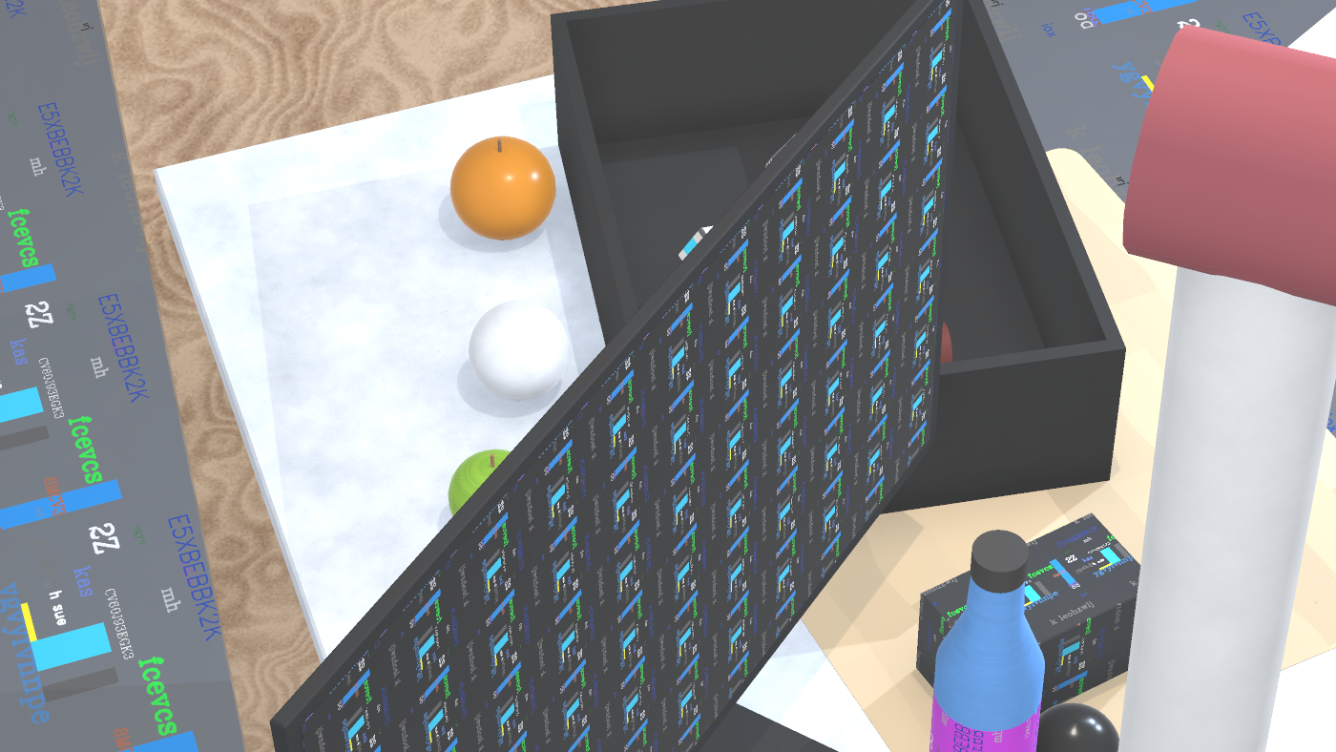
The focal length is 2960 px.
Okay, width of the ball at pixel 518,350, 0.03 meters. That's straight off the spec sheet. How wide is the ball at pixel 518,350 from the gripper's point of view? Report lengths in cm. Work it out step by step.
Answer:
Physical size = 3.0 cm, as given
There's nothing to calculate: the width is 3.0 cm.
